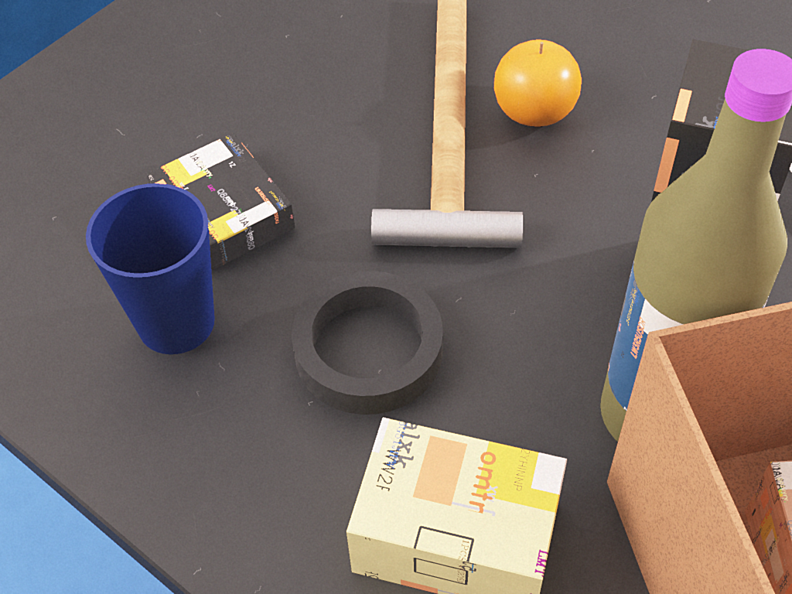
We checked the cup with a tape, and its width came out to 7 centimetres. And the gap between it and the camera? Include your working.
Actual size ≈ 7.0 cm, as given
Endpoints: (115, 294), (209, 239)
Size in the image = √((209 - 115)² + (294 - 239)²) = 109 px
Focal length ≈ 1130 px
Depth = focal length · actual size / size in the image = 1130 · 7.0 / 109 = 72.6 cm
